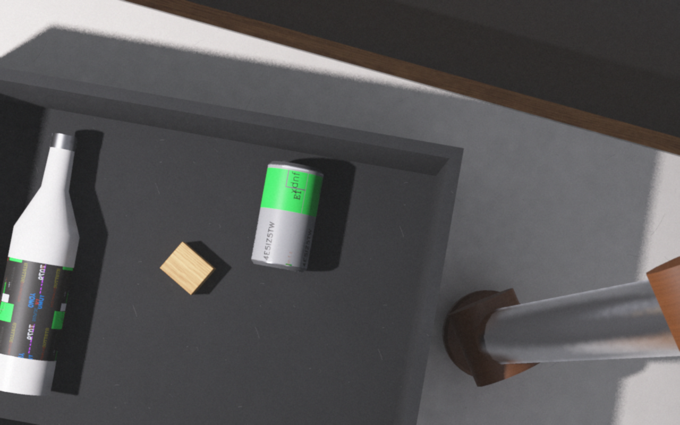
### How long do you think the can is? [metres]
Maybe 0.12 metres.

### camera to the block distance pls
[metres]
It's 1.52 metres away.

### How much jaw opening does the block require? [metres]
The block: about 0.05 metres.

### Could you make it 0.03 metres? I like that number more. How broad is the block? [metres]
That'd be about 0.05 metres.

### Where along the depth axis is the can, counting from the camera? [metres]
Approximately 1.48 metres.

